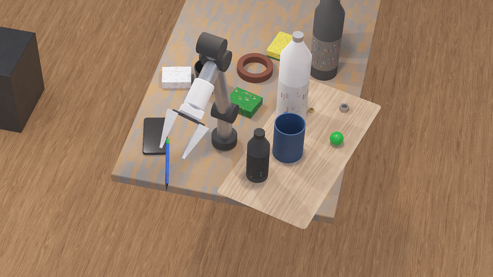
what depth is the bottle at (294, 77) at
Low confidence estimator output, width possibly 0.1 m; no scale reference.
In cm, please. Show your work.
True span: about 8.7 cm
Opposite edges: (278, 73), (310, 76)
Apparent span = sqrt((310 - 278)^2 + (76 - 73)^2) = 32 px
Focal length: about 990 px
Distance = focal length * true span / apparent span = 990 * 8.7 / 32 = 269.2 cm
